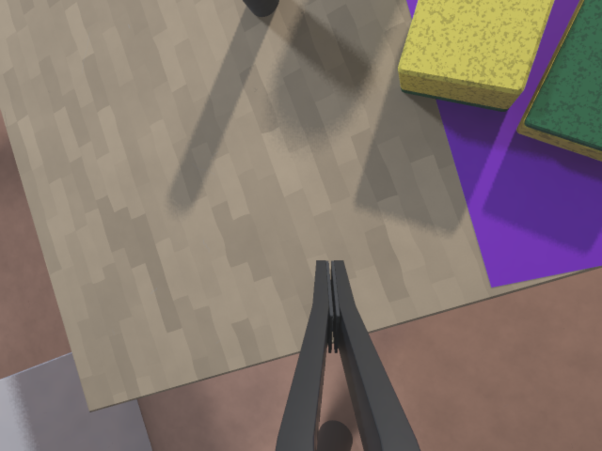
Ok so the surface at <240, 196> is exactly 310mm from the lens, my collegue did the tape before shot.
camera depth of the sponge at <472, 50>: 218mm
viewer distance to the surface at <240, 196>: 310mm
